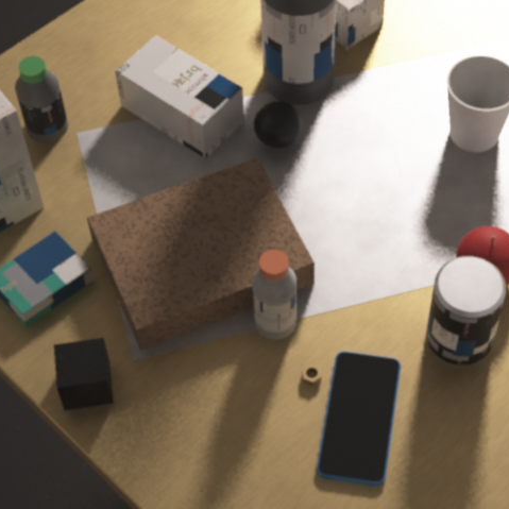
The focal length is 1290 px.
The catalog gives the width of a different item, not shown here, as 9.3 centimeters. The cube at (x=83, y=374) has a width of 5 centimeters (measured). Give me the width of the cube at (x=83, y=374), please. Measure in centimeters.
5 centimeters
